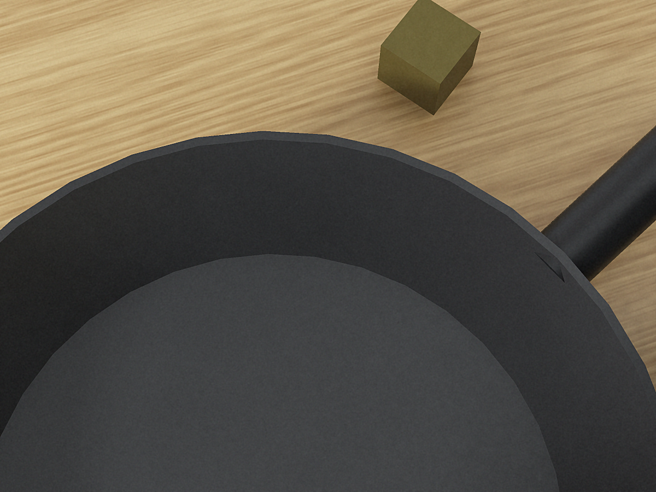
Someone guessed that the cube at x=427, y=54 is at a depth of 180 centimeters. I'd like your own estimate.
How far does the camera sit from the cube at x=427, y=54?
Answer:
42 centimeters
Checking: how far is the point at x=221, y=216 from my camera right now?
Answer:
41 centimeters
